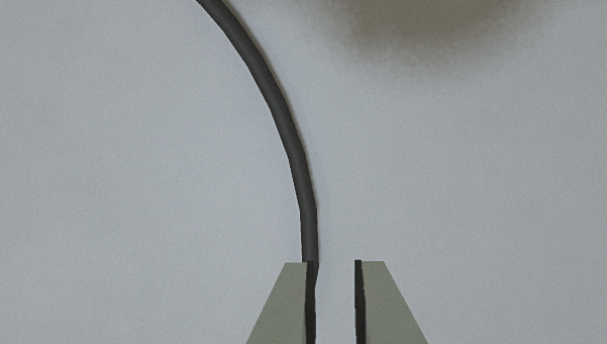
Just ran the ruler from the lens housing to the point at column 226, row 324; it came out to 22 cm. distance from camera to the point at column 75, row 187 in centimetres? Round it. ~20 cm.
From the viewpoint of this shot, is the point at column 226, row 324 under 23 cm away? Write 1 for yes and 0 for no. 1
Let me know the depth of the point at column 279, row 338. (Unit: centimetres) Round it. ~9 cm.
